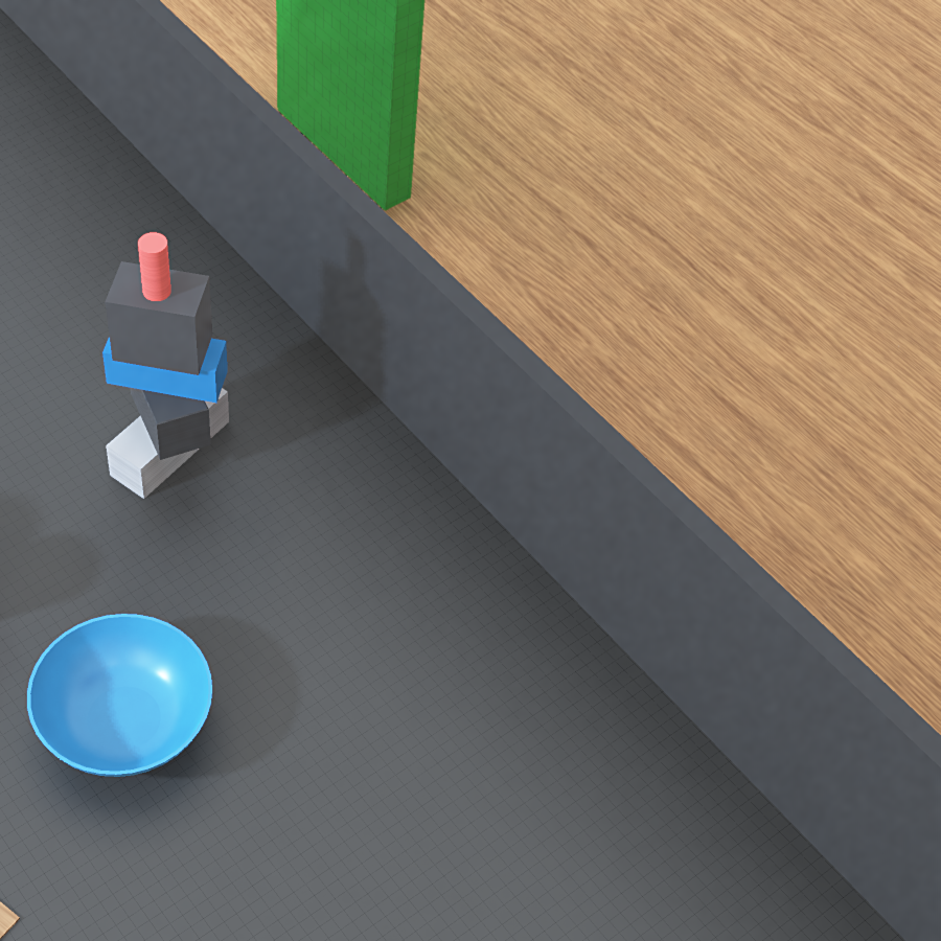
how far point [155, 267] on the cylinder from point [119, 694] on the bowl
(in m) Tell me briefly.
0.37 meters or so.
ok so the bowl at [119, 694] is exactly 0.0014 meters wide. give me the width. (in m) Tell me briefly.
I think there's been a mix-up: it looks like 0.15 meters, not 0.0014 meters.
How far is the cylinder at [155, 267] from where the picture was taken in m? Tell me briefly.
I'd estimate 1.46 meters.
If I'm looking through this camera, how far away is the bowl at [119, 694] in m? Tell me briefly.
Somewhere near 1.5 meters.
